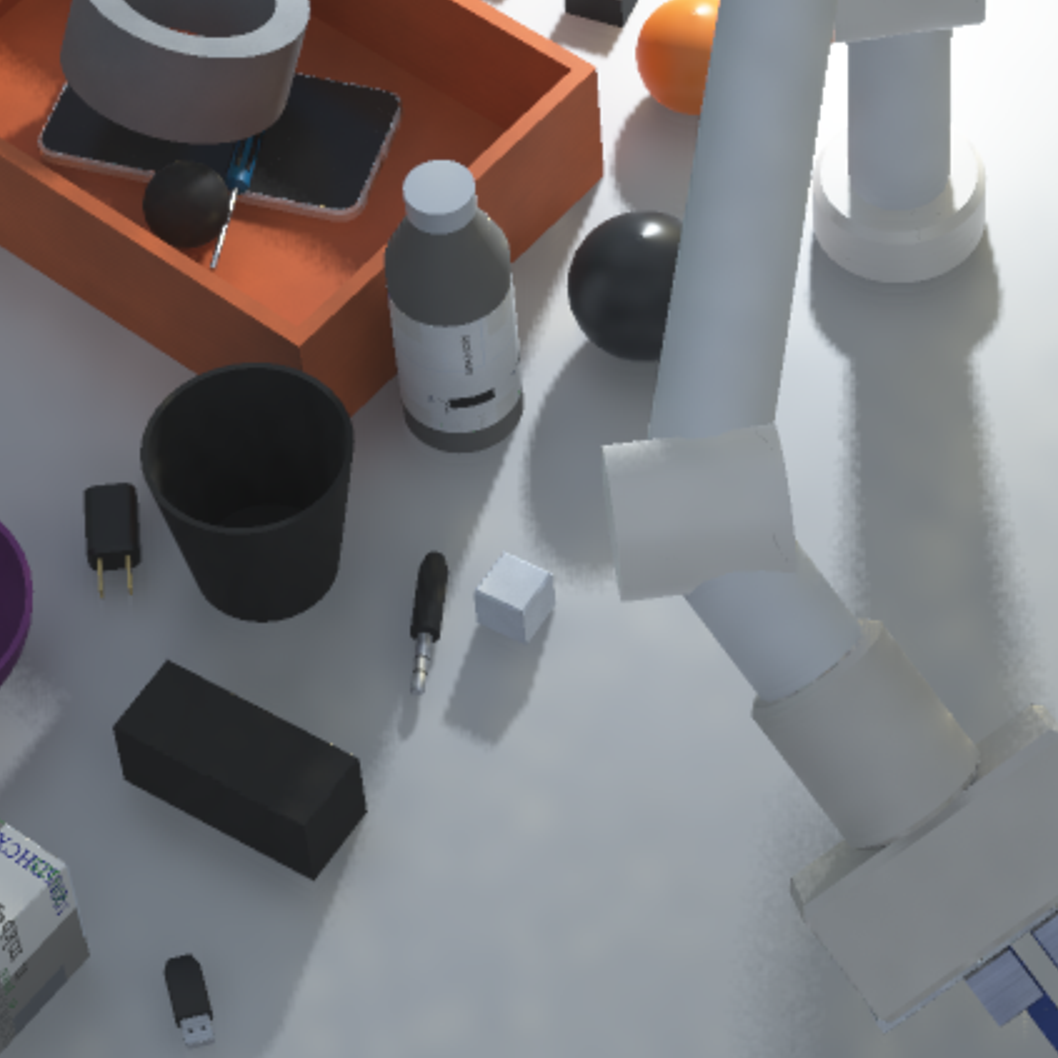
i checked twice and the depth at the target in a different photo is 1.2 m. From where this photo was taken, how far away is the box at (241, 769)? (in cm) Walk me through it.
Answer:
True size ~ 5.2 cm
Endpoints: (211, 823), (269, 713)
Size in the image = sqrt((269 - 211)**2 + (823 - 713)**2) = 124 px
Focal length ~ 4860 px
Distance from the camera = focal length * true size / size in the image = 4860 * 5.2 / 124 = 203.8 cm
